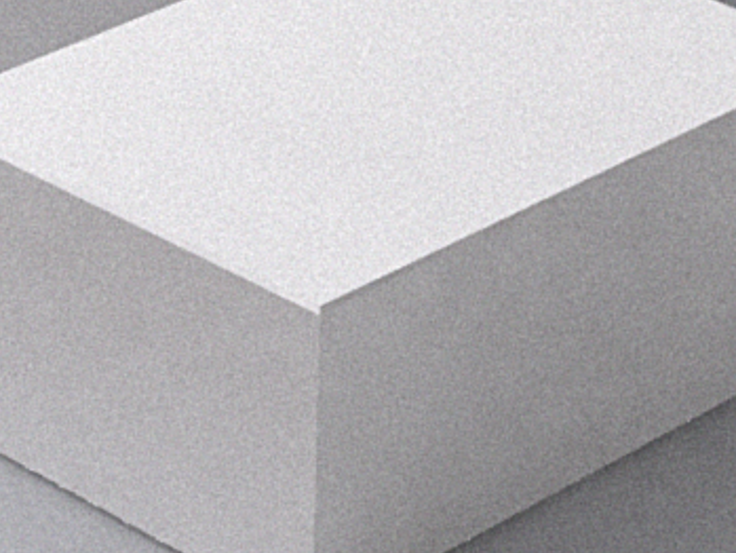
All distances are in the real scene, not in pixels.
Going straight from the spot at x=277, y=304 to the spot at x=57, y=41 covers 19 centimetres.
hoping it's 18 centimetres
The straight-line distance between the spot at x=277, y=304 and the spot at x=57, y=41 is 19 centimetres.
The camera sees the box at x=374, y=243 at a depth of 61 centimetres.
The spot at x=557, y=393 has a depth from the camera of 64 centimetres.
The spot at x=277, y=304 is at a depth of 60 centimetres.
